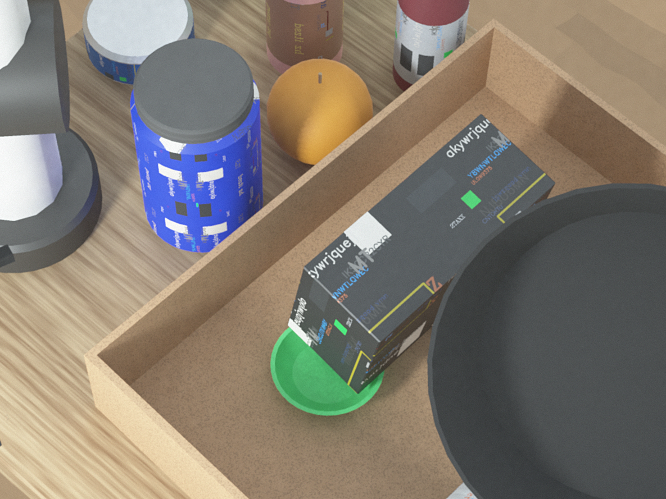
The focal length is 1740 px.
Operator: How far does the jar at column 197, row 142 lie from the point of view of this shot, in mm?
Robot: 1144 millimeters
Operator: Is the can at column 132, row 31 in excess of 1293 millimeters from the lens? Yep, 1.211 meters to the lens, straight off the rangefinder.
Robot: No
